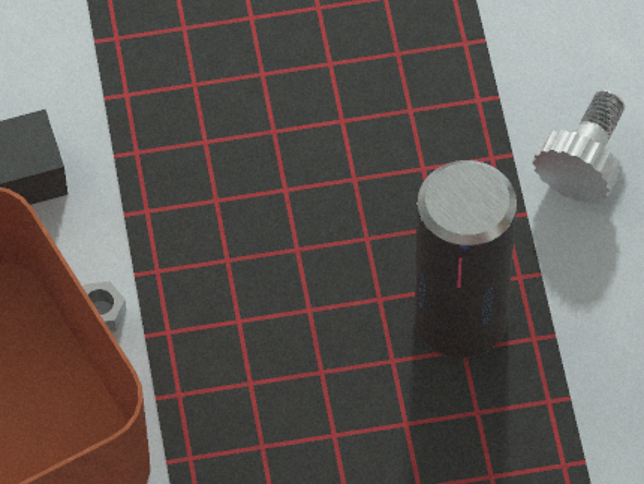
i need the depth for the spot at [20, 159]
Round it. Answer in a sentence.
I'd say 2 meters.

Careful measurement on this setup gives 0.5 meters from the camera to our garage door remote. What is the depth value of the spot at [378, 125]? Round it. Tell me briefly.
Maybe 2.1 meters.

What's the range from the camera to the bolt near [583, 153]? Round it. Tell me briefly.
Approximately 2 meters.

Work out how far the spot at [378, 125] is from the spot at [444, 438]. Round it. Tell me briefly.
Close to 0.2 meters.

